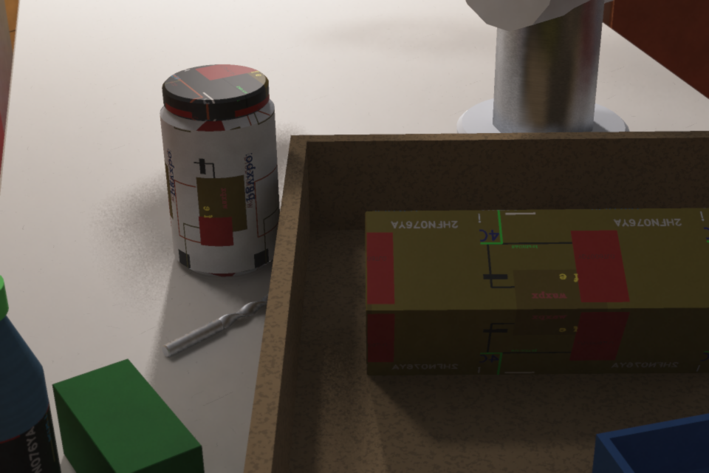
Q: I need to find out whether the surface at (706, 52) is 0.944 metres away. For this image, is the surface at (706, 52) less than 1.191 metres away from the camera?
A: No
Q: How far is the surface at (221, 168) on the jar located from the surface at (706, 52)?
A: About 1.442 metres.
